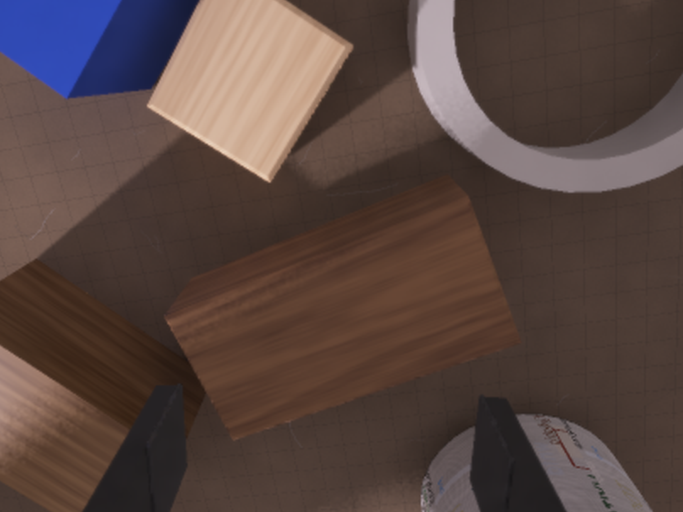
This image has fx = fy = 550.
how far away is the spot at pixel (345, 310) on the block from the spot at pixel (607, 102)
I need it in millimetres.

102 mm.

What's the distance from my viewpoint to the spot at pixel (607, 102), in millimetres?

173 mm.

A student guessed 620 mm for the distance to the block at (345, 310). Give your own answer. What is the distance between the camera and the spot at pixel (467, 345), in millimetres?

162 mm.

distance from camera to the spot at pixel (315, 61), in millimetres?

133 mm.

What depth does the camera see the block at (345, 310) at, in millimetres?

158 mm.

